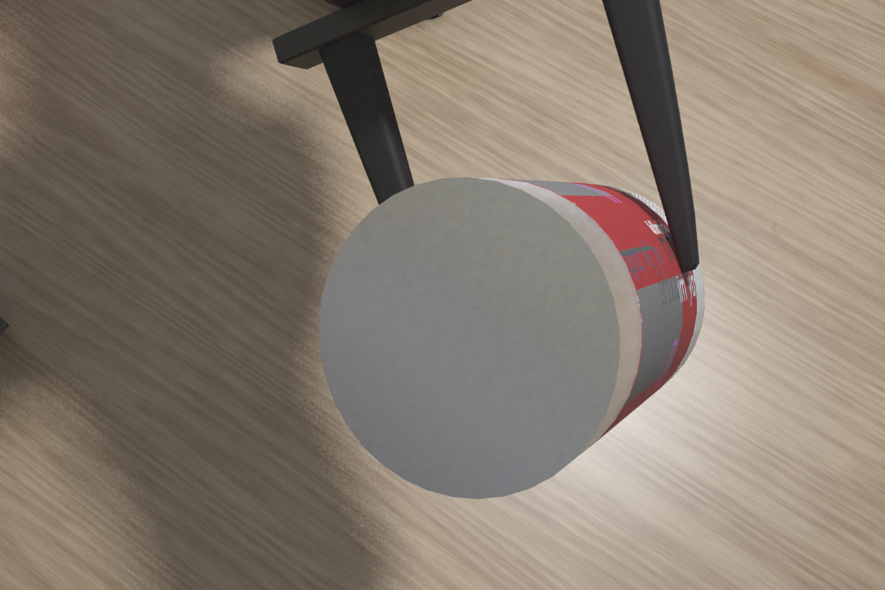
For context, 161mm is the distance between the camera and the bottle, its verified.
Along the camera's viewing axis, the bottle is 161mm out.
